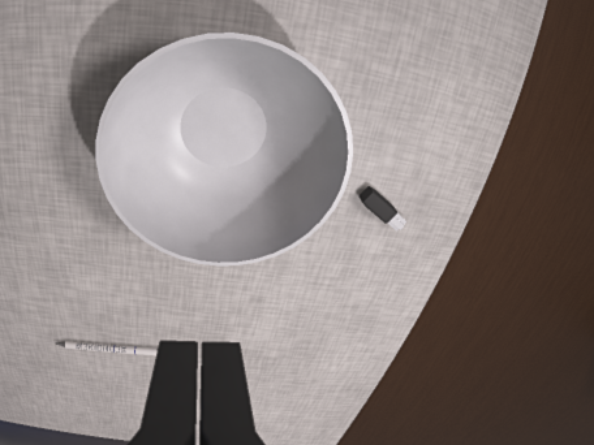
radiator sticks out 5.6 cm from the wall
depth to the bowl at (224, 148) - 30.3 cm
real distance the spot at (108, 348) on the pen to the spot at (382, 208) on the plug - 29.4 cm
